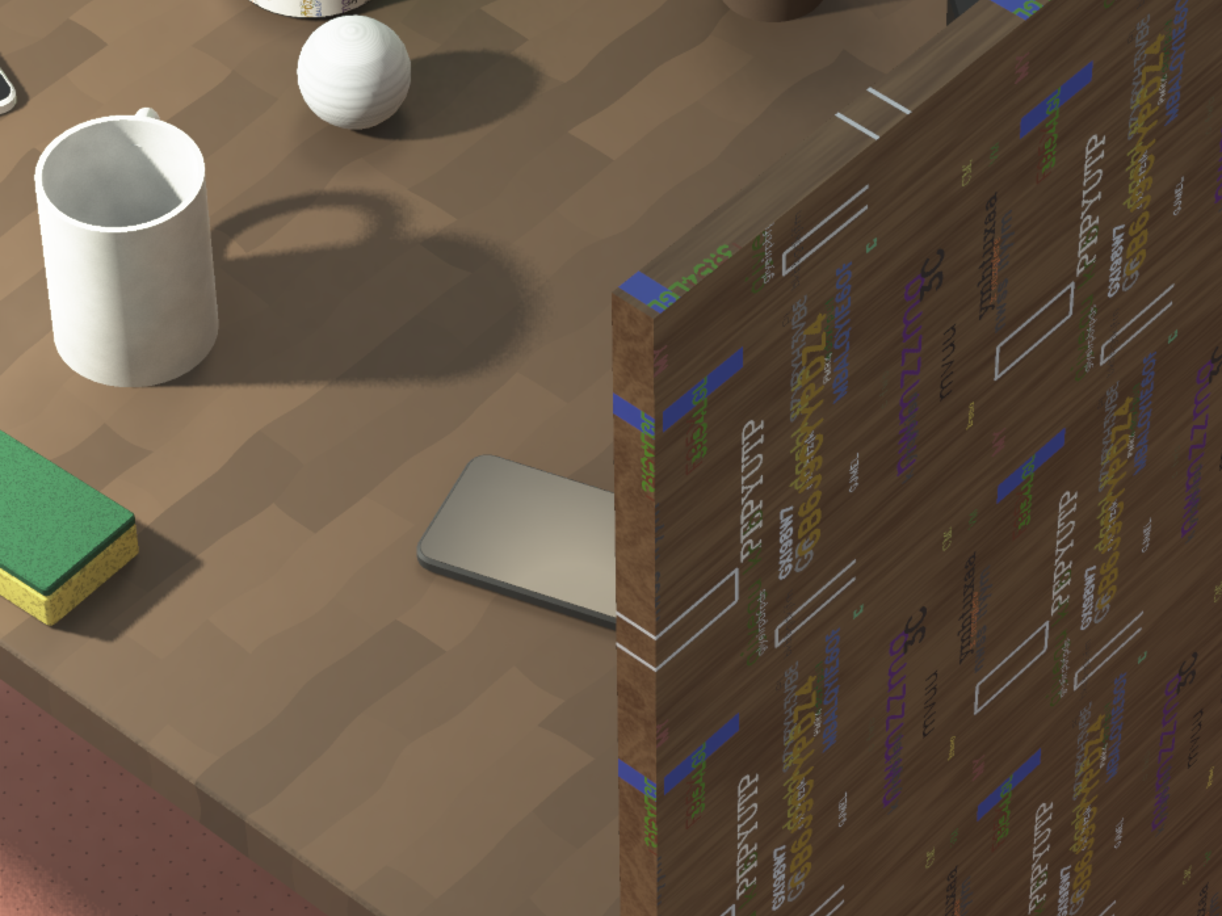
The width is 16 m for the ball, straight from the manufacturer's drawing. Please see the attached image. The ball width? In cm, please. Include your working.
16 m can't be right, so I'll go by the picture.
Distance ≈ 263.0 cm
Edges: (298, 72), (410, 72)
Span in the image = 410 − 298 = 112 px
Focal length ≈ 5300 px
True span = distance × span in the image / focal length = 263.0 × 112 / 5300 = 5.6 cm
